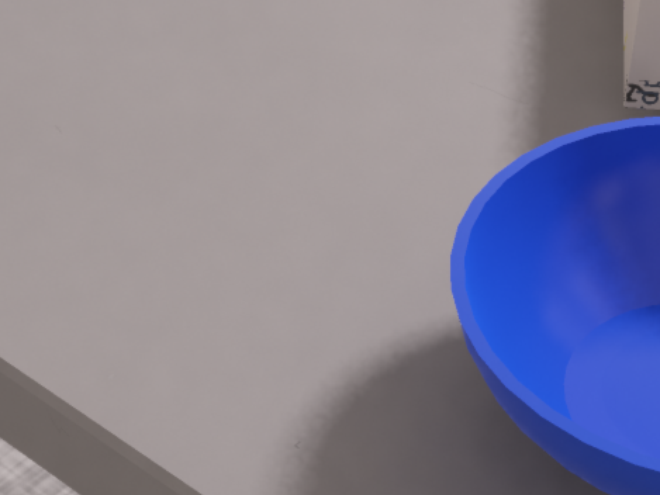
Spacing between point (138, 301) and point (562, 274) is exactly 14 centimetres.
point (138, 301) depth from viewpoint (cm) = 54.5
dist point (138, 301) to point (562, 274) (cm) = 14
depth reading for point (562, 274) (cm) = 52.7
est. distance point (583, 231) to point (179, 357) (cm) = 13.7
